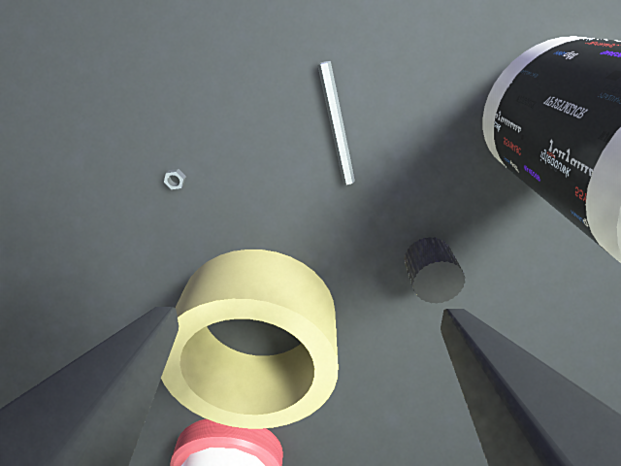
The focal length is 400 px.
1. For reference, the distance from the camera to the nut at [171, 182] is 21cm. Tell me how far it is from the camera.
21cm
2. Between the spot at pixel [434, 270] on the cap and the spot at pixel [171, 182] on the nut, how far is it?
14.3cm
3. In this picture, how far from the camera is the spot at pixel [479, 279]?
23.8cm
